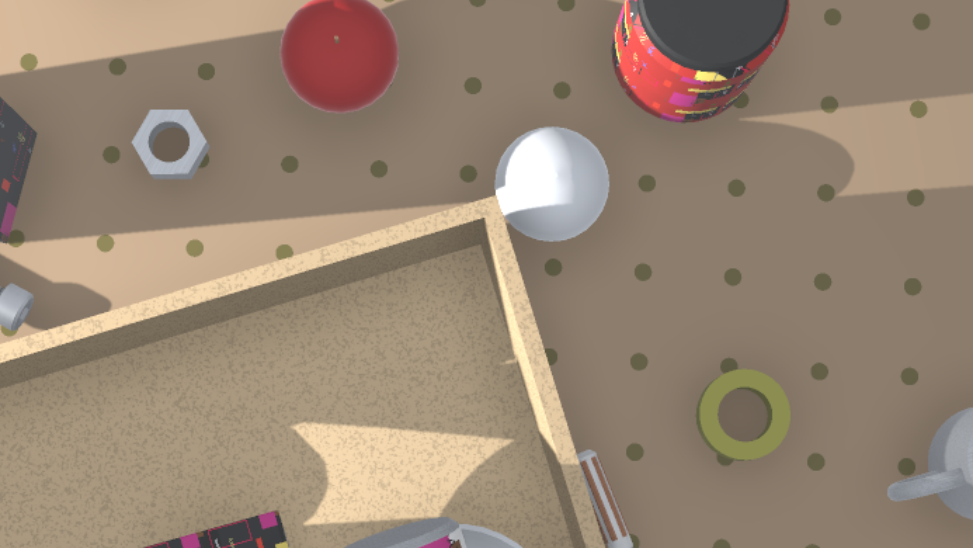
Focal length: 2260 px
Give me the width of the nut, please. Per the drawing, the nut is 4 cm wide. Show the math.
Physical size = 4.0 cm, as given
There's nothing to calculate: the width is 4.0 cm.
